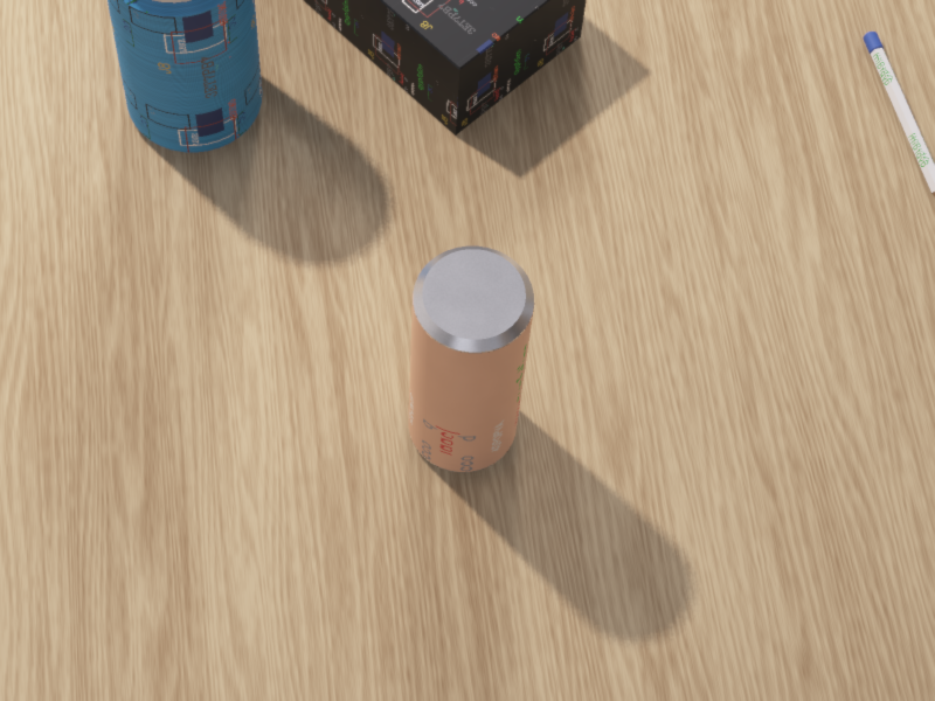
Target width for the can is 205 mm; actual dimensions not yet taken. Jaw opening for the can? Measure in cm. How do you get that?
Depth ≈ 90.9 cm
Opposite edges: (410, 357), (524, 361)
Apparent size = sqrt((524 - 410)^2 + (361 - 357)^2) = 114 px
Focal length ≈ 2040 px
Real size = depth * apparent size / focal length = 90.9 * 114 / 2040 = 5.1 cm
